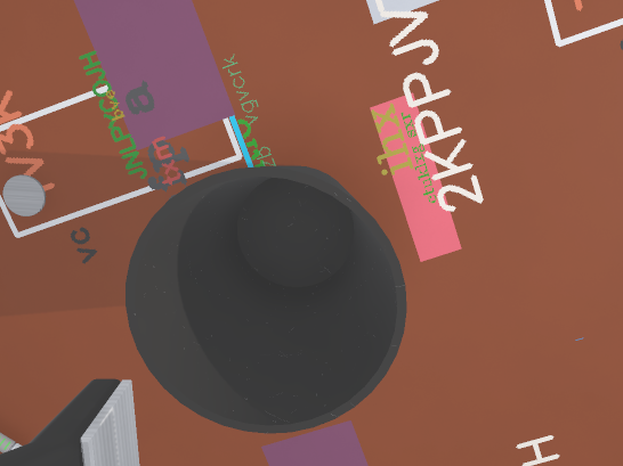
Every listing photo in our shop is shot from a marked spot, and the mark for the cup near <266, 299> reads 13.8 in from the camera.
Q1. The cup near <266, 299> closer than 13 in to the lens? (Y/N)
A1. N

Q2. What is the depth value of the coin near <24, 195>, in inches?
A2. 14.6 in

